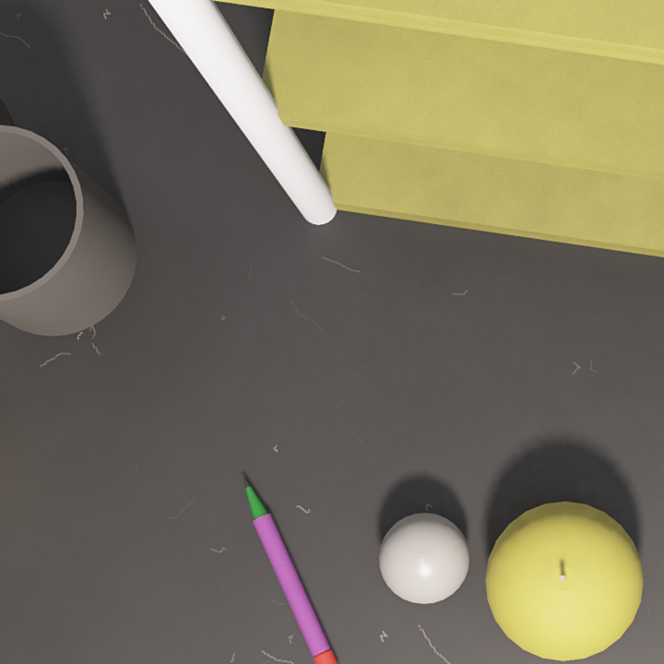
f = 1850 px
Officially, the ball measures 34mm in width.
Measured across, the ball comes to 34mm.
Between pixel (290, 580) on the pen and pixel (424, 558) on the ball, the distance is 62mm.
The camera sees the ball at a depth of 699mm.
